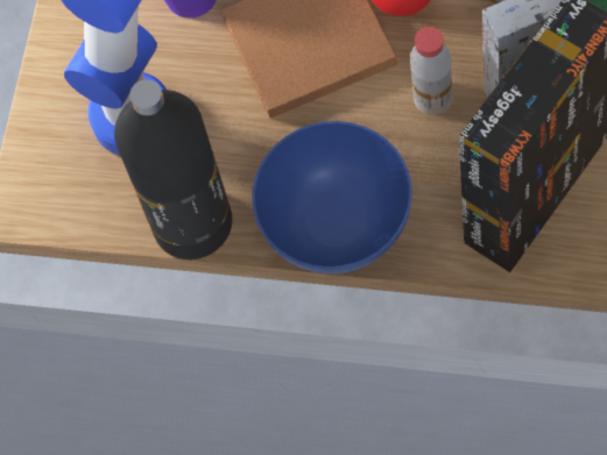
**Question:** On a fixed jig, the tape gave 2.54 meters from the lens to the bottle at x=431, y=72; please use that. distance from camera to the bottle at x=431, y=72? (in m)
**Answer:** That's 2.54 meters.

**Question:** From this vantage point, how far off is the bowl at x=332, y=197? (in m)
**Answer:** The camera is 2.59 meters from the bowl at x=332, y=197.

